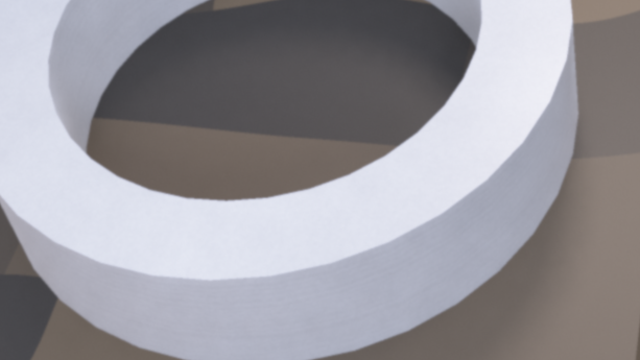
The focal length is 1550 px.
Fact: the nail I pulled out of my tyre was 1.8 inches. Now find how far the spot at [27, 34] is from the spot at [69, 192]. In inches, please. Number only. 1.5
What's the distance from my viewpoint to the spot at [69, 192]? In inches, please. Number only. 9.8
